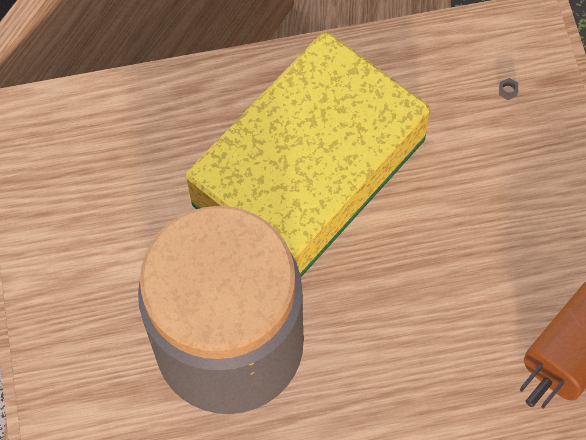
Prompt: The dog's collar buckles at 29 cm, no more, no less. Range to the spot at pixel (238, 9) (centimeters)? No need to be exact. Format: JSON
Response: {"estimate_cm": 108}

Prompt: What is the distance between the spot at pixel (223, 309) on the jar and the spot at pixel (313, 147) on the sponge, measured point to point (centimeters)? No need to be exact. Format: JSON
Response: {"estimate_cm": 13}

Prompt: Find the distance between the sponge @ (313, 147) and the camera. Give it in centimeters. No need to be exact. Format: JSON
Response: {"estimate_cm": 70}

